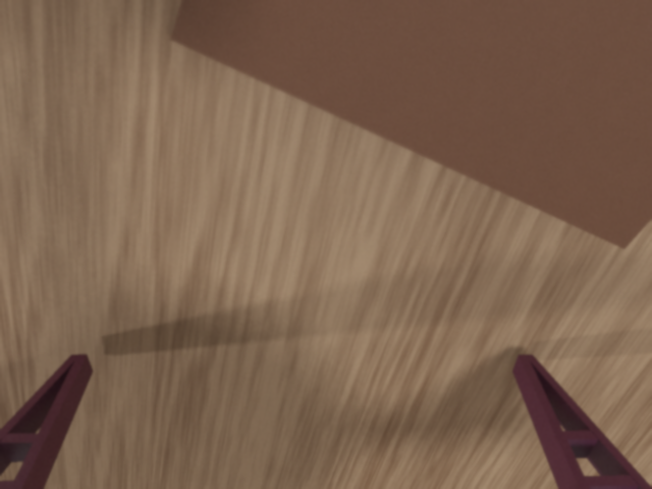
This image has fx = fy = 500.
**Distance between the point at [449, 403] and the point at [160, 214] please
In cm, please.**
~8.6 centimetres

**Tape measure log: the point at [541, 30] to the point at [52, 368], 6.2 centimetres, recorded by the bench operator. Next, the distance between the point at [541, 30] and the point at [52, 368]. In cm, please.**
6.2 centimetres

